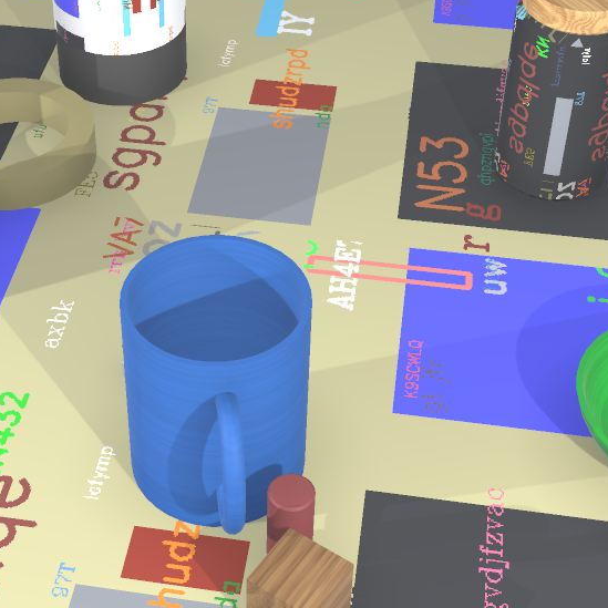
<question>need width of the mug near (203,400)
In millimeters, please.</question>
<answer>83 millimeters</answer>
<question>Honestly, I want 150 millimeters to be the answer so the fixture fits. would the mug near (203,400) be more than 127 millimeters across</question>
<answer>No</answer>
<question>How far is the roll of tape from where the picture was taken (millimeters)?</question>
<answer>833 millimeters</answer>
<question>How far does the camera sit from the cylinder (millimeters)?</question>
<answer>615 millimeters</answer>
